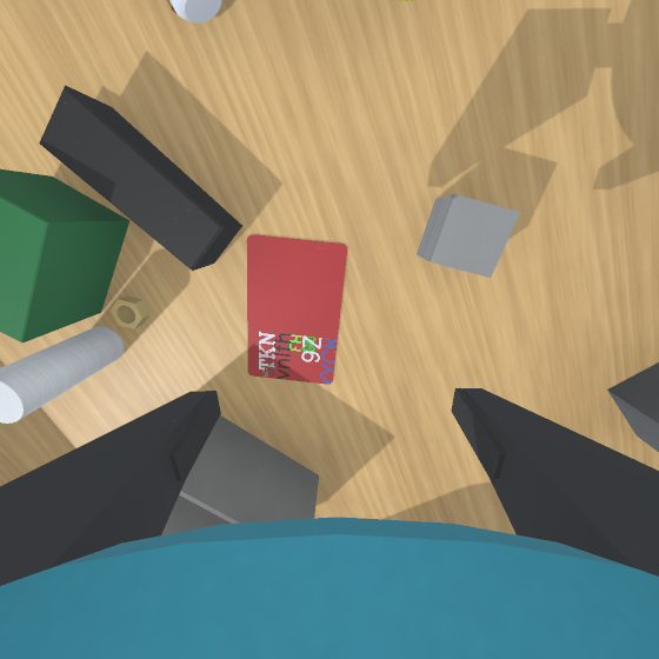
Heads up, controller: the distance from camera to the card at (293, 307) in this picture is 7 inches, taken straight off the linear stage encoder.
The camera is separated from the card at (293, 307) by 7 inches.
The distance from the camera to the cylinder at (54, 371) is 5.9 inches.
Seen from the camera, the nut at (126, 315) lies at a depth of 7.2 inches.
